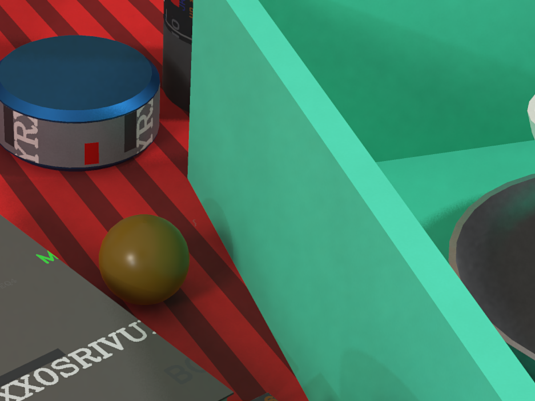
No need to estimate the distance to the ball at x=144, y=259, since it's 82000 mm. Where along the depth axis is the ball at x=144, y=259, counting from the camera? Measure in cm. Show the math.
82000 mm can't be right, so I'll go by the picture.
Actual size ≈ 3.9 cm
Edges: (99, 259), (189, 259)
Apparent size = 189 − 99 = 90 px
Focal length ≈ 1680 px
Depth = focal length × actual size ÷ apparent size = 1680 × 3.9 ÷ 90 = 72.8 cm
